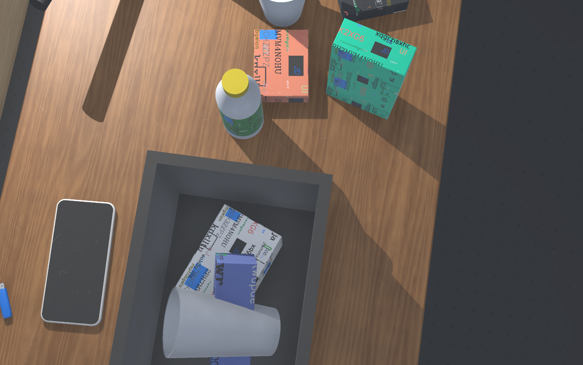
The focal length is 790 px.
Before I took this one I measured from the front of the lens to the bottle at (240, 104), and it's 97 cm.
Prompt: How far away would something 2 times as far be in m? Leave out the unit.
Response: 1.94

